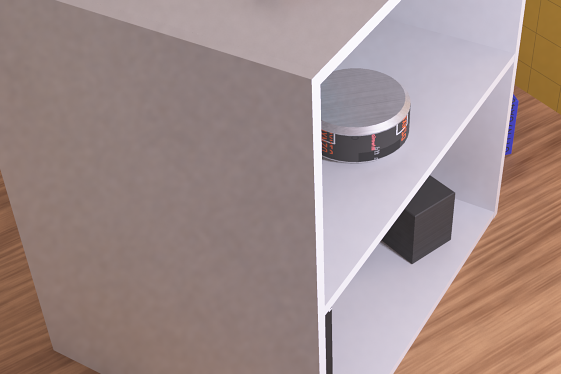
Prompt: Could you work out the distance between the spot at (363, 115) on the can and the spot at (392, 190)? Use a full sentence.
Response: Between the spot at (363, 115) on the can and the spot at (392, 190), the distance is 6.1cm.

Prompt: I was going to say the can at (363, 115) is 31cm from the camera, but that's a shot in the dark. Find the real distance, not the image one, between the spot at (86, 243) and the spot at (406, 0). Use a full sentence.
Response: From the spot at (86, 243) to the spot at (406, 0) it is 36.1cm.

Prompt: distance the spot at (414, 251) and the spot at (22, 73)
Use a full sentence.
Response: From the spot at (414, 251) to the spot at (22, 73) it is 41.9cm.

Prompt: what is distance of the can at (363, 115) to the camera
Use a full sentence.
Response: In camera coordinates, the can at (363, 115) has a depth of 75.3cm.

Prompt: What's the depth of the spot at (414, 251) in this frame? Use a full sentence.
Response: The camera is separated from the spot at (414, 251) by 93cm.

